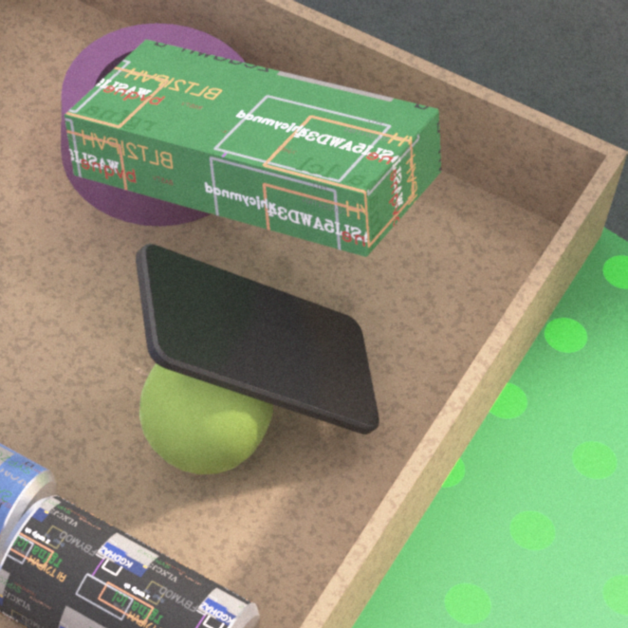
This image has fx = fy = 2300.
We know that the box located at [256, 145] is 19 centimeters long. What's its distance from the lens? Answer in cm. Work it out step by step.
Real size ≈ 19.0 cm (given)
Opposite edges: (74, 105), (426, 188)
Size in pixels = sqrt((426 - 74)^2 + (188 - 105)^2) = 362 px
Distance = focal length * real size / size in pixels = 2300 * 19.0 / 362 = 120.7 cm
